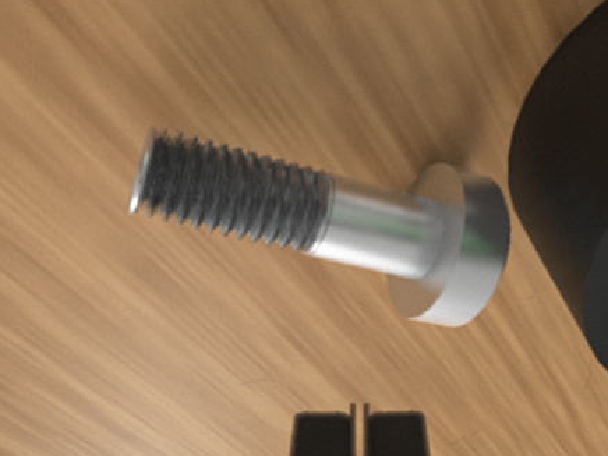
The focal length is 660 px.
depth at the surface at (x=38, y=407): 21.1 cm
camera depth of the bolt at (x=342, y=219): 14.2 cm
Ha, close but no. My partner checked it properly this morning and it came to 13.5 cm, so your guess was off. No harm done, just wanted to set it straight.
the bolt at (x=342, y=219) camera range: 13.5 cm
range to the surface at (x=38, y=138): 14.7 cm
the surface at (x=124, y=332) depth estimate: 18.6 cm
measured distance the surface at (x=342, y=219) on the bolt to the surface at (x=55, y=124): 6.5 cm
